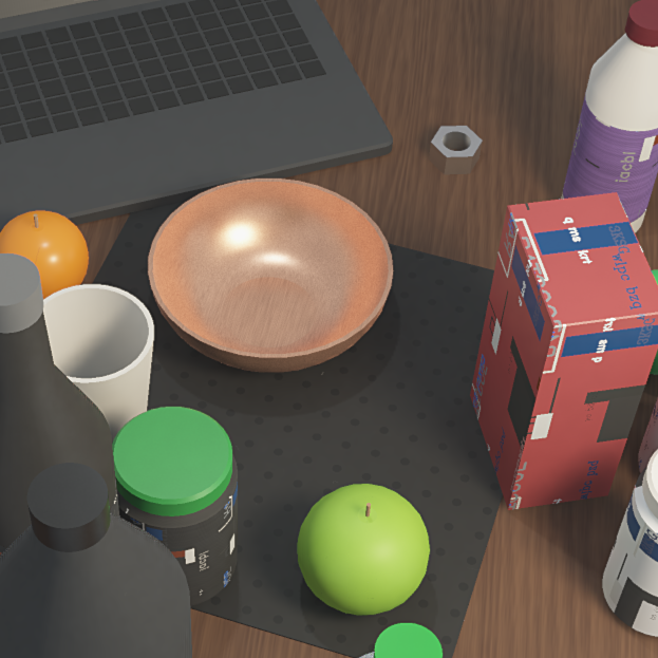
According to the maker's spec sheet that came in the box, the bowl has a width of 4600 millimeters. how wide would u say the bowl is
I think there's been a mix-up: it looks like 156 millimeters, not 4600 millimeters.
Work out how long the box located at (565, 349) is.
about 191 millimeters
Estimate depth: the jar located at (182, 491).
about 835 millimeters
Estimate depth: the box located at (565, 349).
about 842 millimeters
